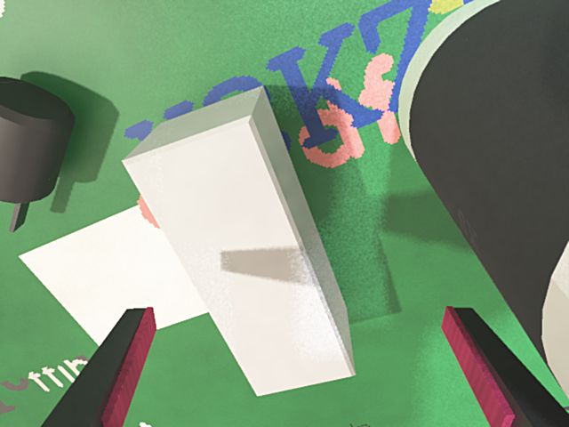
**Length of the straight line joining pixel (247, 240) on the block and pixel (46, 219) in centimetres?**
approx. 8.7 centimetres

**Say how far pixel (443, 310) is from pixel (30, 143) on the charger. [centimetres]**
approx. 15.4 centimetres

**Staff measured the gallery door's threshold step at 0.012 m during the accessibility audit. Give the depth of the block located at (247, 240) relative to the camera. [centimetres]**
approx. 11.3 centimetres

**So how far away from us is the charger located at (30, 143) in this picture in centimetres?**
approx. 11.5 centimetres

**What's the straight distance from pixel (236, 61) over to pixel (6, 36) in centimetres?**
approx. 6.8 centimetres

